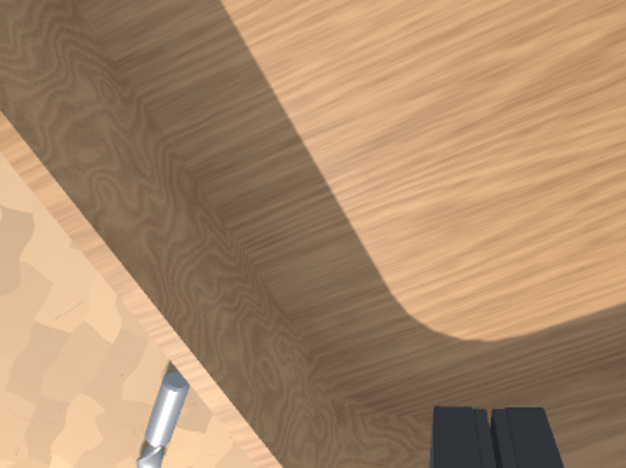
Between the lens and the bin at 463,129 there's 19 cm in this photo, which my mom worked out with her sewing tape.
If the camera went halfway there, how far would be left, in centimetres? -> 9.5 cm
